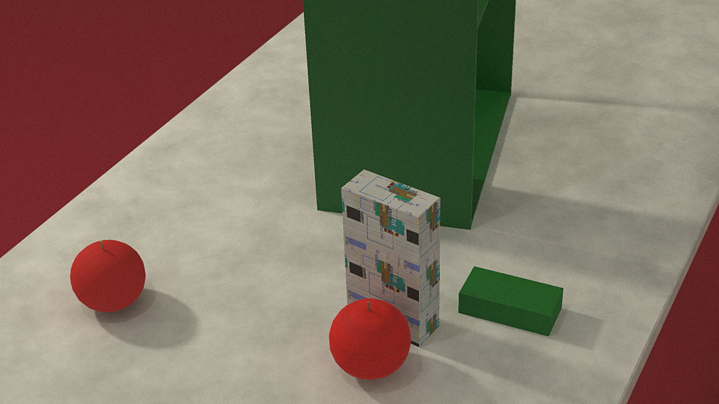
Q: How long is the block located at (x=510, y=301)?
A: About 10.1cm
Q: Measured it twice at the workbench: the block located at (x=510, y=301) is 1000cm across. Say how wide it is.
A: Roughly 5.3cm. The 1000cm figure must have the wrong number or unit.
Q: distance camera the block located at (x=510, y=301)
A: About 113.8cm
